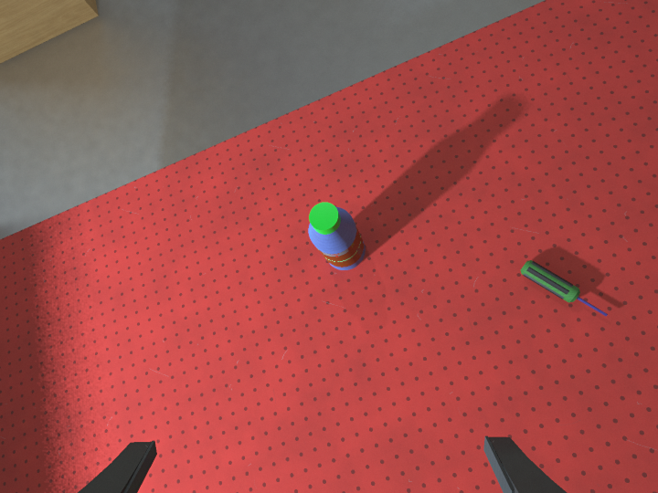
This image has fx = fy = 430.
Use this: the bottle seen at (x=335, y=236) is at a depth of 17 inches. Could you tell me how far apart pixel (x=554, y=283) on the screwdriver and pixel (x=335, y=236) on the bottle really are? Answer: 9.1 inches
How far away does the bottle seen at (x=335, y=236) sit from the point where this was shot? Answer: 17 inches
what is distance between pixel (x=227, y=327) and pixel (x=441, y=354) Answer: 10.1 inches
